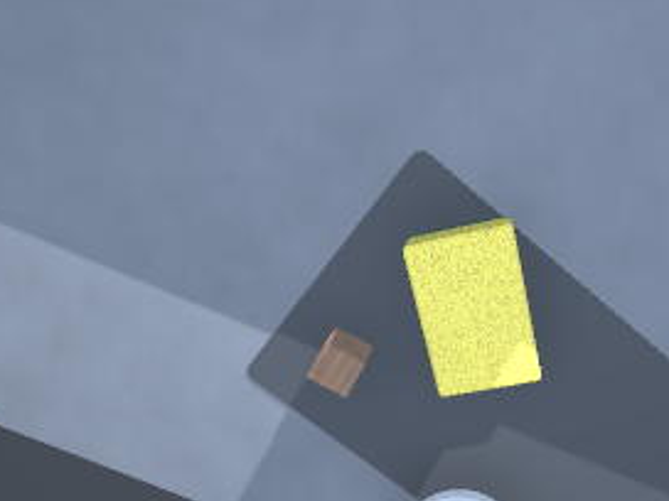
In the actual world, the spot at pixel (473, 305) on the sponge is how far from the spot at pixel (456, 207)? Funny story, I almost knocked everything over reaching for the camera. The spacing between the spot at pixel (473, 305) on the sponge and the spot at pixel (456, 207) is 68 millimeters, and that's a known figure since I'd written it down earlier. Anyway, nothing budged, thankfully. 68 millimeters
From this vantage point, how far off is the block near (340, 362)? approximately 402 millimeters
